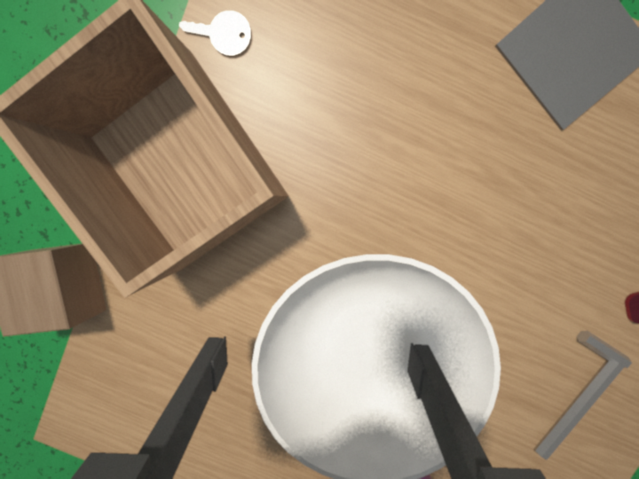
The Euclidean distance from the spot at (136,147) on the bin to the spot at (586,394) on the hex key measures 0.337 m.
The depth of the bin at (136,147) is 0.203 m.
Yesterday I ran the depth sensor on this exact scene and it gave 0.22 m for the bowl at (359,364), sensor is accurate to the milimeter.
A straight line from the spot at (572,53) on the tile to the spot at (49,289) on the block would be 0.341 m long.
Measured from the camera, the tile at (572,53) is 0.192 m away.
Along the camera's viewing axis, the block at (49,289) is 0.187 m out.
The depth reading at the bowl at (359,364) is 0.22 m.
